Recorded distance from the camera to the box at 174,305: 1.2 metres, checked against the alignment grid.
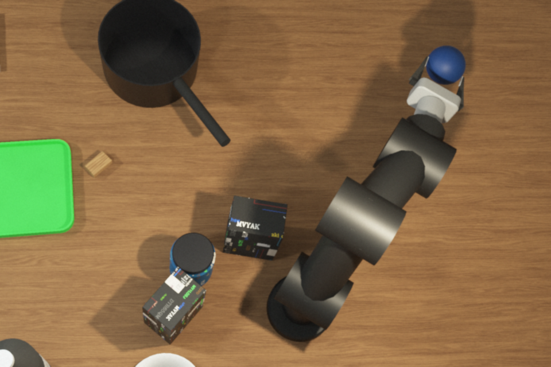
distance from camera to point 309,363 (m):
1.32
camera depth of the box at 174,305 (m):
1.2
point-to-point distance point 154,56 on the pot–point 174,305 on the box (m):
0.44
